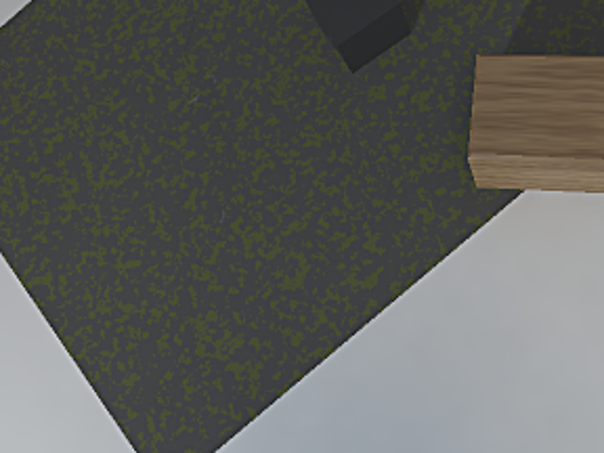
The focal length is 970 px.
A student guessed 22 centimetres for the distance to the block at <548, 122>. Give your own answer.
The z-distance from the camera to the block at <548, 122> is 31.3 centimetres.
